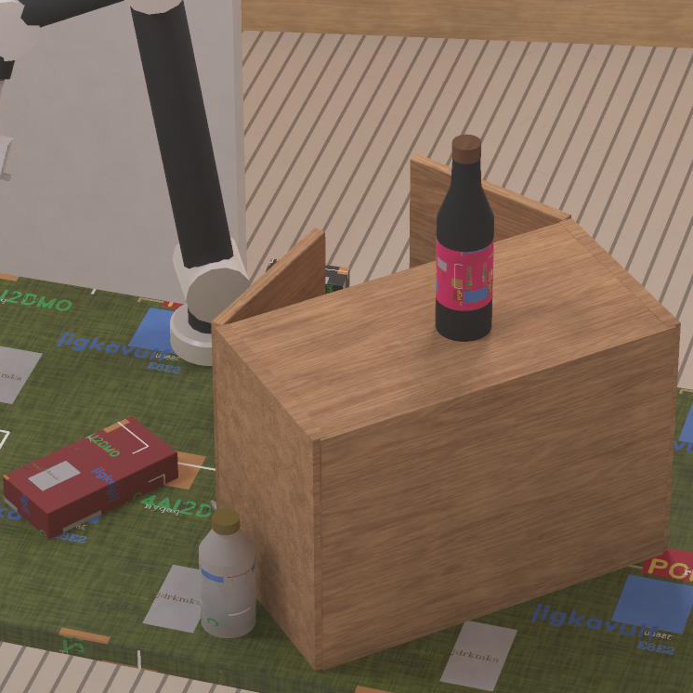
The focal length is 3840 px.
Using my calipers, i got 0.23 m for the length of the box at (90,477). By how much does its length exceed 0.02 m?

0.21 m

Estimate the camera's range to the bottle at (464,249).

4.84 m

